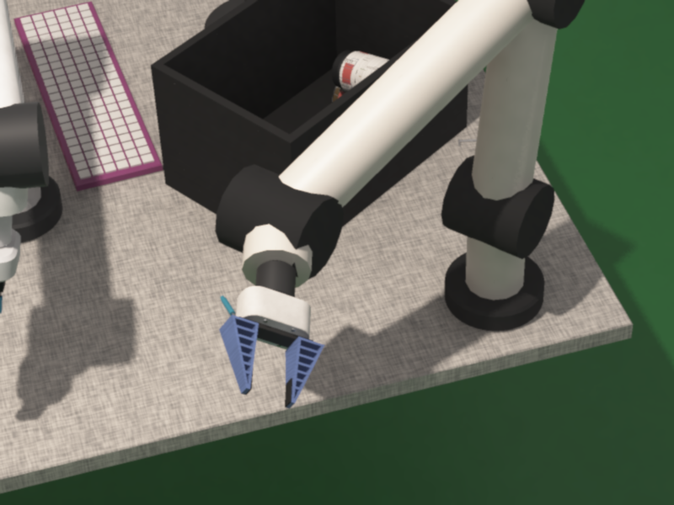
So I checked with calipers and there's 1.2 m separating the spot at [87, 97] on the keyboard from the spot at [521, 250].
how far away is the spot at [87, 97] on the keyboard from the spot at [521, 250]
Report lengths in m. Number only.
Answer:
1.2
